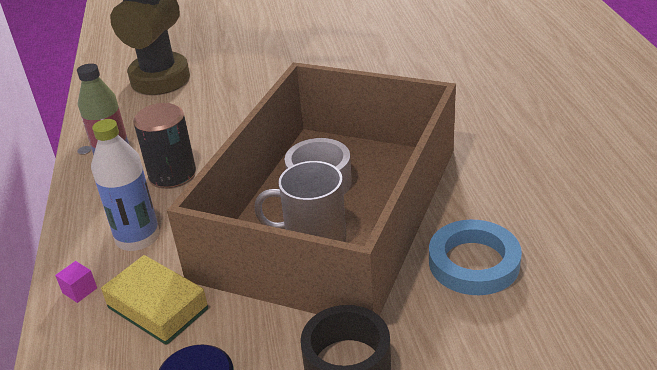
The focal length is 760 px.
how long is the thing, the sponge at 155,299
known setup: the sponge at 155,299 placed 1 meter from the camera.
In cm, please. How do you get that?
Distance = 100.0 cm (your figure)
Edges: (118, 274), (193, 322)
Span in the image = √((193 - 118)² + (322 - 274)²) = 89 px
Physical span = distance × span in the image / focal length = 100.0 × 89 / 760 = 11.7 cm
